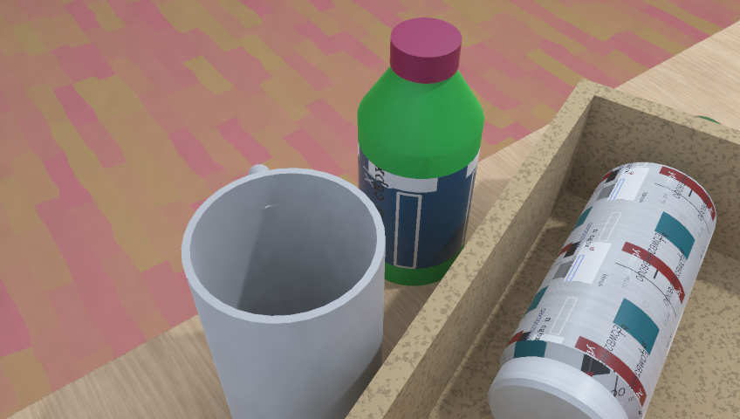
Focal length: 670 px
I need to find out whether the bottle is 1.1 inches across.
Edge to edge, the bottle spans 2.2 inches.
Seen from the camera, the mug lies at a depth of 12.3 inches.
